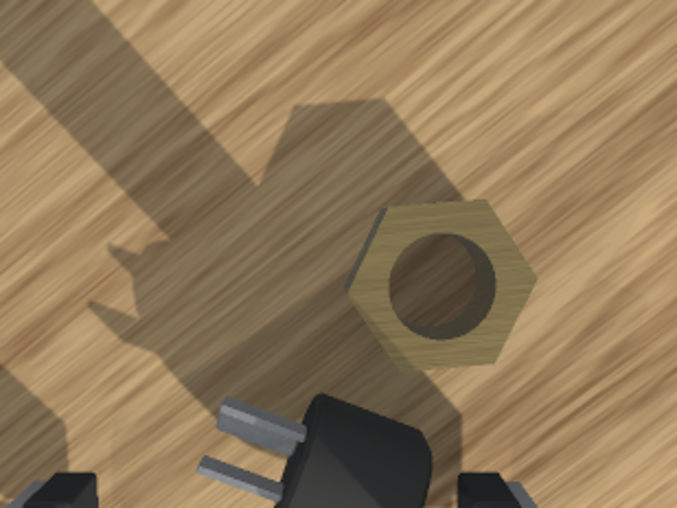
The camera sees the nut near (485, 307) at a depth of 0.139 metres.
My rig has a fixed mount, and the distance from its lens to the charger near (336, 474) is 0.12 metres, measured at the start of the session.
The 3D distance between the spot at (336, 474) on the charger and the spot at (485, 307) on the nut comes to 0.044 metres.
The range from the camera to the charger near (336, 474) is 0.12 metres.
